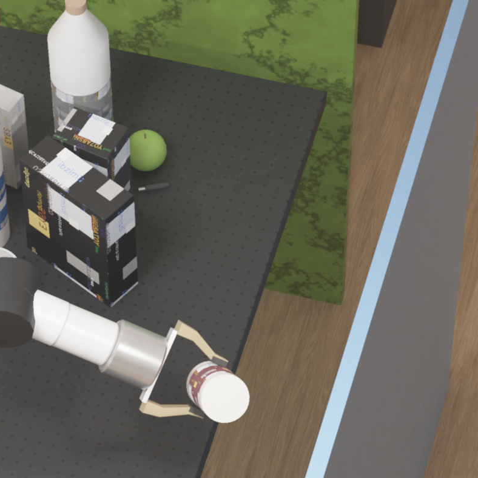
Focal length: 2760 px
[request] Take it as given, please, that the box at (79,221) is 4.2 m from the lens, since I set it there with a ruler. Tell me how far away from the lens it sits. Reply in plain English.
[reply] The depth is 4.2 m.
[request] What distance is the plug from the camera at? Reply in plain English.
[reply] 4.4 m.
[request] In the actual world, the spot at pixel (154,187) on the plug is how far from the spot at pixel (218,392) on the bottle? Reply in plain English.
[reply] It comes to 0.8 m.
